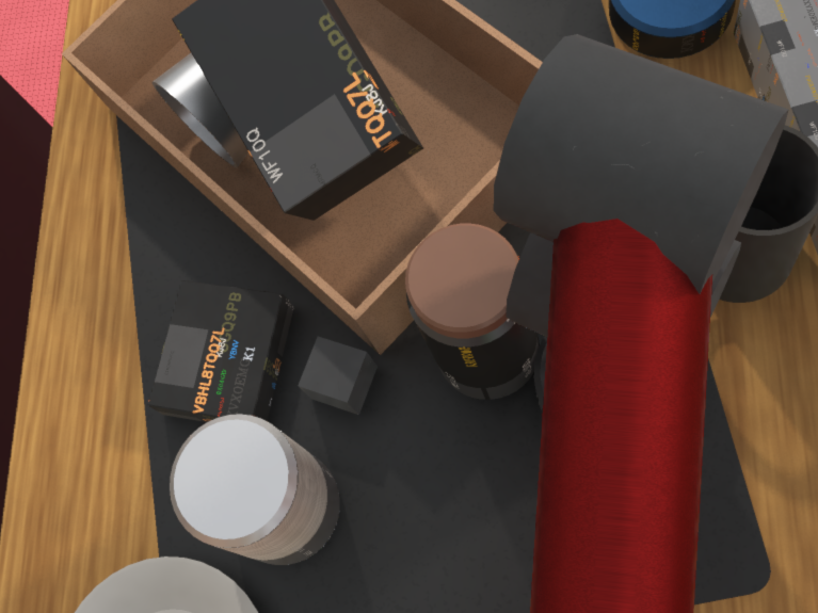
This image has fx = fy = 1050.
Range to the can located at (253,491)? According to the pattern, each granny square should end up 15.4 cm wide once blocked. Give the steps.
Real size ≈ 7.1 cm
Edge pixels: (235, 553), (277, 427)
Apparent size = √((277 − 235)² + (553 − 427)²) = 133 px
Depth = focal length × real size / apparent size = 1050 × 7.1 / 133 = 56.1 cm
